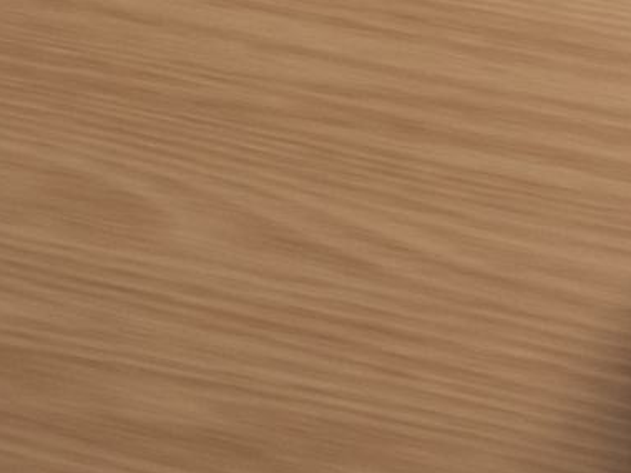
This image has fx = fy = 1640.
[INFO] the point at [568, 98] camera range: 65.1 centimeters
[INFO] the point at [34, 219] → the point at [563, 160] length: 20.4 centimeters
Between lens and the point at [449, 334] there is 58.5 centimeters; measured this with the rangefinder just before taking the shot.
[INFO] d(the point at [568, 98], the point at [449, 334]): 12.4 centimeters
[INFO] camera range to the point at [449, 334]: 58.5 centimeters
